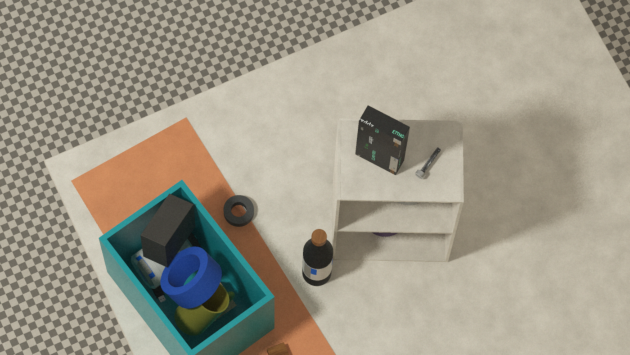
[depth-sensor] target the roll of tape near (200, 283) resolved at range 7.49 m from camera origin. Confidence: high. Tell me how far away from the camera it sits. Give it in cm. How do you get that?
Depth = 749.0 cm, as given
There's nothing to calculate: the depth is 749.0 cm.
